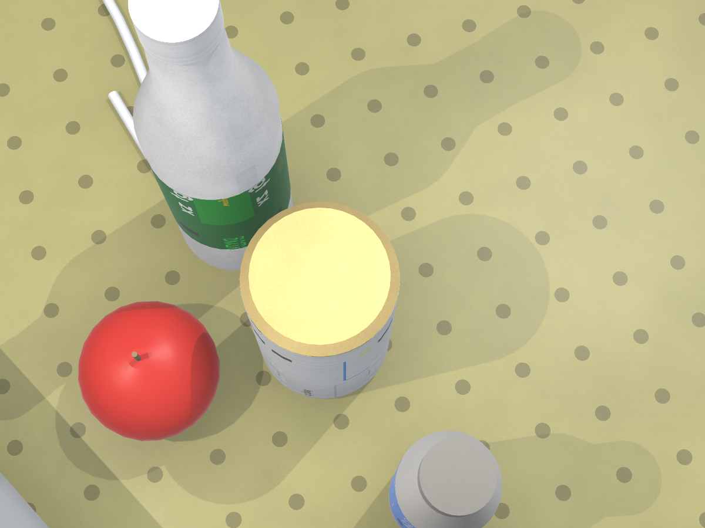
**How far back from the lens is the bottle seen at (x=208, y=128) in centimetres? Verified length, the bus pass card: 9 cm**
about 43 cm

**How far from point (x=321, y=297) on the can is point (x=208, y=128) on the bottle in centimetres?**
about 8.3 cm

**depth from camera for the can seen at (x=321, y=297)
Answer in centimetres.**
about 45.9 cm

